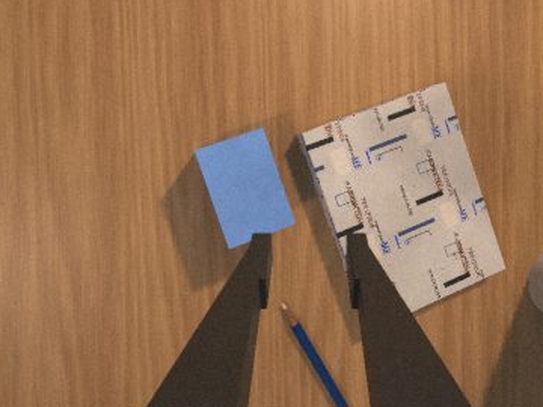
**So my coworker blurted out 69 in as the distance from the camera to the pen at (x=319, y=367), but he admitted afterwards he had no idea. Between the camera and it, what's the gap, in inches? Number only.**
15.2

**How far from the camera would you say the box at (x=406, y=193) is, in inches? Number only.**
14.3

